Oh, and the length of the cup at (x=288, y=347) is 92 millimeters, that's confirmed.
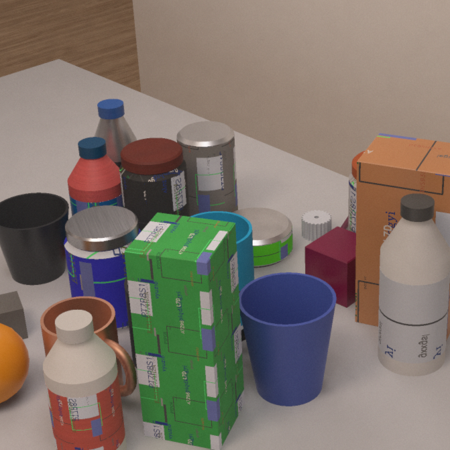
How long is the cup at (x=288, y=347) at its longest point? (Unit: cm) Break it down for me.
True size = 9.2 cm (as stated)
No estimate is needed, so the answer is 9.2 cm.
